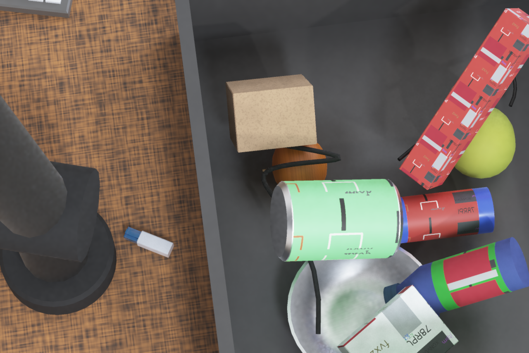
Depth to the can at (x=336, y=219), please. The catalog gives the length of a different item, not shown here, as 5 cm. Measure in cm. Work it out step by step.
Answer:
True size ≈ 12.5 cm
Edge pixels: (270, 221), (403, 218)
Size in pixels = √((403 − 270)² + (221 − 218)²) = 133 px
Focal length ≈ 1510 px
Depth = focal length × true size ÷ size in pixels = 1510 × 12.5 ÷ 133 = 141.9 cm
